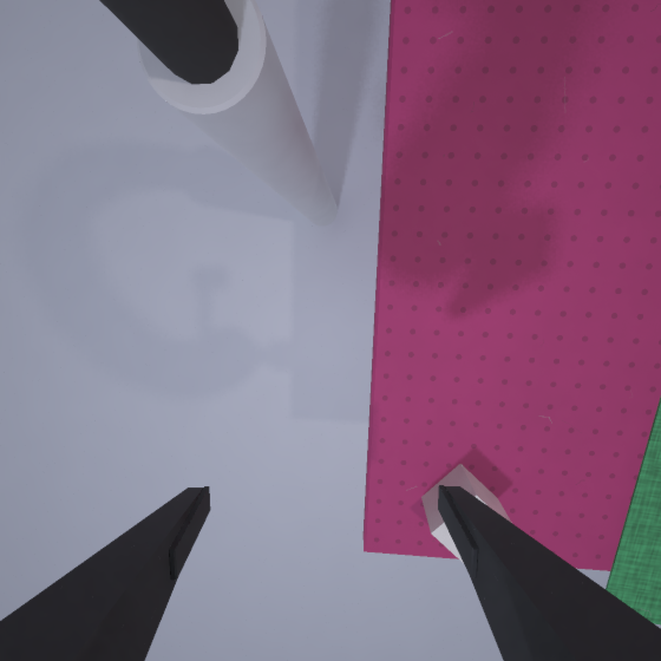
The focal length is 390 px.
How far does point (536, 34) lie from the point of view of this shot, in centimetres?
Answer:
26.4 centimetres.
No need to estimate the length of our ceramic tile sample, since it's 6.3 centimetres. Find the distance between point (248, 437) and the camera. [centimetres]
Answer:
129.5 centimetres.
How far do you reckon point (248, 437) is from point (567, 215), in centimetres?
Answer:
119.1 centimetres.
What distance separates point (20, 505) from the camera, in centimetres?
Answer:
140.6 centimetres.
